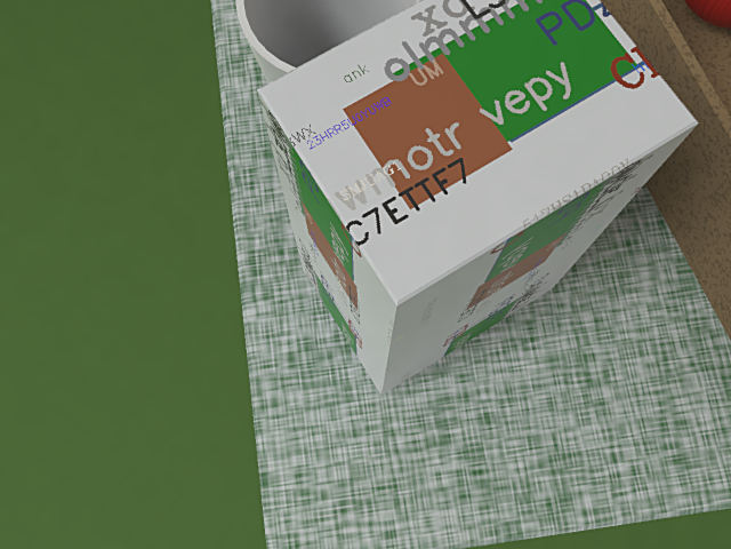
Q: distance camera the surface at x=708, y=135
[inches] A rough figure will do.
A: Around 12 in.
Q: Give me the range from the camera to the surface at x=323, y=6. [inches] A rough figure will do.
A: 14 in or so.
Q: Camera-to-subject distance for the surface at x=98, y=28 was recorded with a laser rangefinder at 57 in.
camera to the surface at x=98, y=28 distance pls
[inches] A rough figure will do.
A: 57 in.
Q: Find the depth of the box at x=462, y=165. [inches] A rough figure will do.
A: It's 8 in away.
